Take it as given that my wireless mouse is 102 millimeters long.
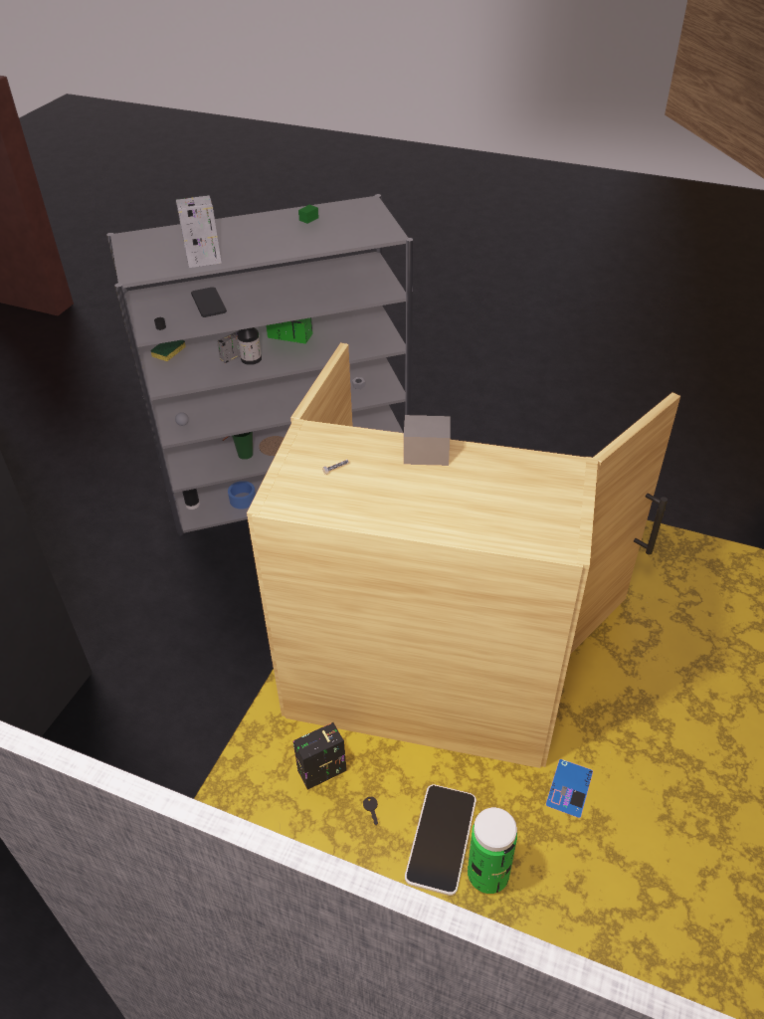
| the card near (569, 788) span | 78 millimeters |
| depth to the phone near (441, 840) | 1272 millimeters |
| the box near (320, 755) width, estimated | 76 millimeters |
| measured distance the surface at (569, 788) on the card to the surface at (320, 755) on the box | 390 millimeters |
